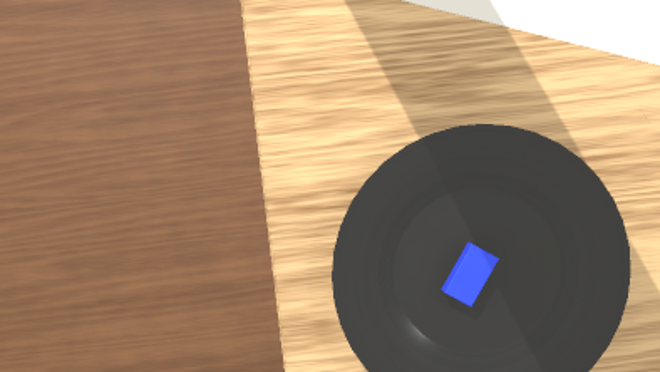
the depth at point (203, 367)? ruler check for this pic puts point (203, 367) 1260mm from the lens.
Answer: It's 1260mm, as stated.
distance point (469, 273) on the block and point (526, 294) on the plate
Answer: I get 46mm.
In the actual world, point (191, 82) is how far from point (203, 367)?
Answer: I get 533mm.
